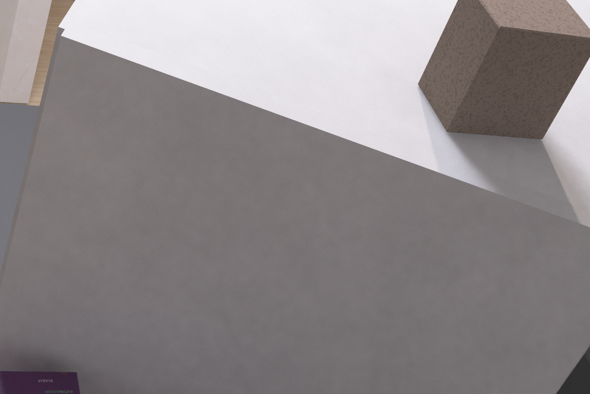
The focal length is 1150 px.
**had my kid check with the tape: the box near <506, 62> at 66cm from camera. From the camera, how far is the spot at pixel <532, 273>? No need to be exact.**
68cm

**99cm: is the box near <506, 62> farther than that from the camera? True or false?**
false

